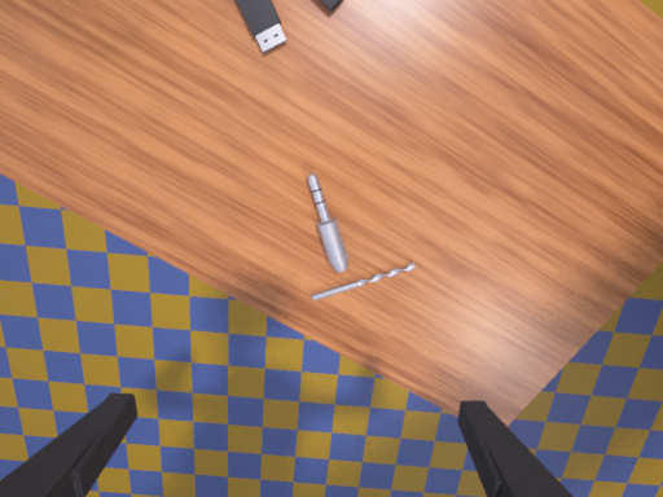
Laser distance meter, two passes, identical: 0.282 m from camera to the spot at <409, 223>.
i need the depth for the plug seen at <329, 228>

roughly 0.269 m

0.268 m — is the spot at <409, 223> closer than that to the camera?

no

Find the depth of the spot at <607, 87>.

roughly 0.252 m

